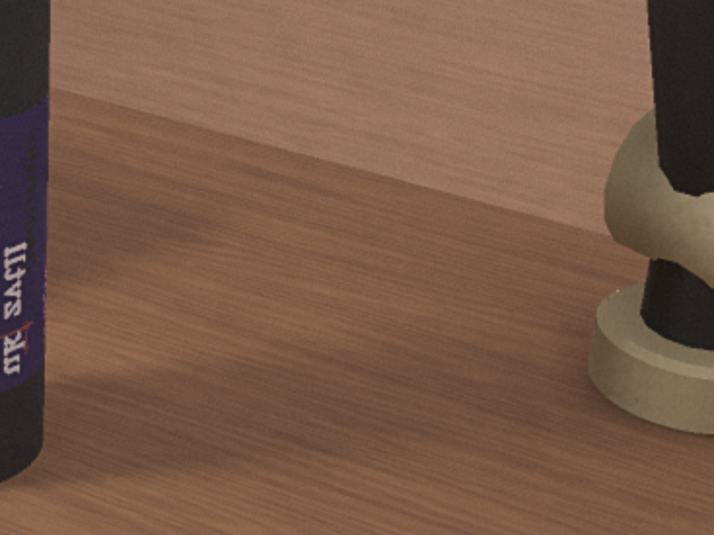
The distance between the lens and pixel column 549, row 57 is 409.4 centimetres.
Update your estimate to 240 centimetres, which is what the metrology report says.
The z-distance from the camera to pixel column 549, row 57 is 240 centimetres.
